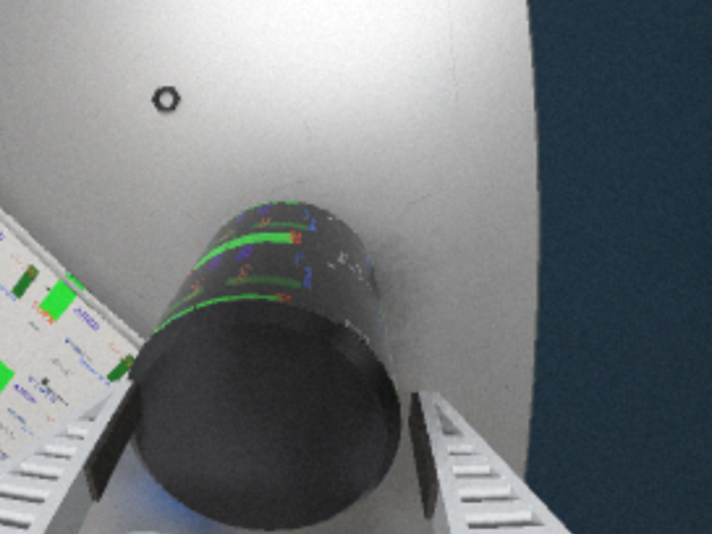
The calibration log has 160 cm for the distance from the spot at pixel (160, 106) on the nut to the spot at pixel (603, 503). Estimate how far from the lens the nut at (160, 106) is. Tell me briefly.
26.3 cm from the camera.

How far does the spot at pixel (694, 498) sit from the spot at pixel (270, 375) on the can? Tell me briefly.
Straight line: 180.4 cm.

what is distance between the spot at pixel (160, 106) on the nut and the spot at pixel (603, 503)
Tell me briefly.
Straight line: 160 cm.

